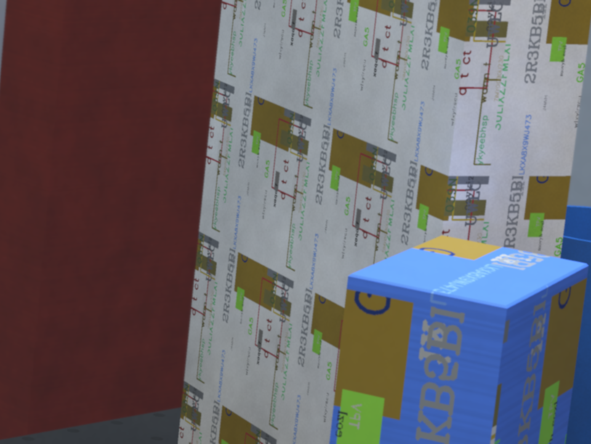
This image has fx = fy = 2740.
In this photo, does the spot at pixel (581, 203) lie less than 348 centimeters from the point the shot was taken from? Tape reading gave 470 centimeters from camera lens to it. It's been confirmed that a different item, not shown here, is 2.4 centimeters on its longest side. no
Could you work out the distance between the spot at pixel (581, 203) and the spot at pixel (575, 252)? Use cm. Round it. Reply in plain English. It comes to 339 centimeters.
